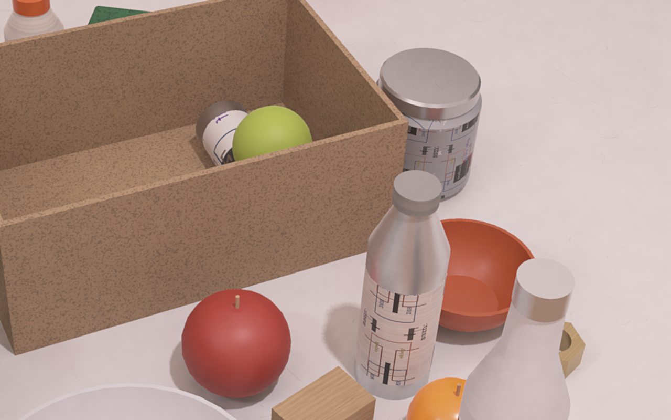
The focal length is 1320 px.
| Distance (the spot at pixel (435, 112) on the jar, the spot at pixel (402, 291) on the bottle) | 21.2 centimeters |
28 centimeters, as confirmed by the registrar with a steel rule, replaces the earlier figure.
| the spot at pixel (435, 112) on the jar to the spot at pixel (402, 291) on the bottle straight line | 28 centimeters |
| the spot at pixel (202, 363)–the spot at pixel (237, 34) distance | 43.2 centimeters |
